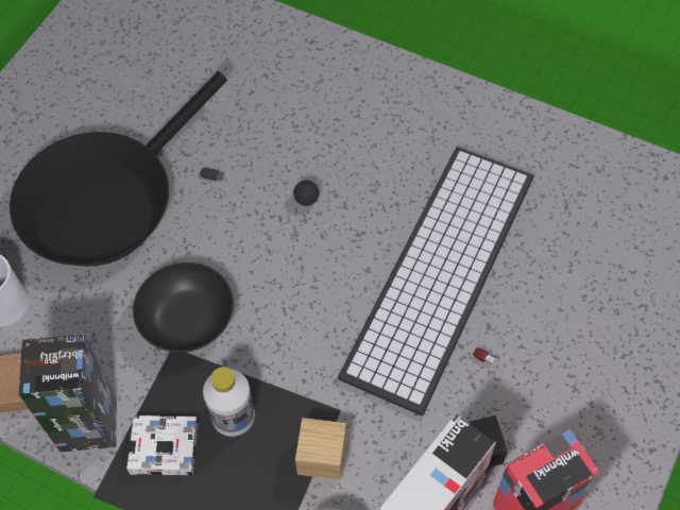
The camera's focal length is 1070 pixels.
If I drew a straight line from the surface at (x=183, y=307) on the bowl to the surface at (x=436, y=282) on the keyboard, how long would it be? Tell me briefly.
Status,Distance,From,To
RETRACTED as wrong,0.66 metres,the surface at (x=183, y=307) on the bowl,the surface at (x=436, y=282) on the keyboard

Around 0.37 metres, point to point.

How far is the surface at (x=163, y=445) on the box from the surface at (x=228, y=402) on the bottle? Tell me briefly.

Estimated: 0.13 metres.

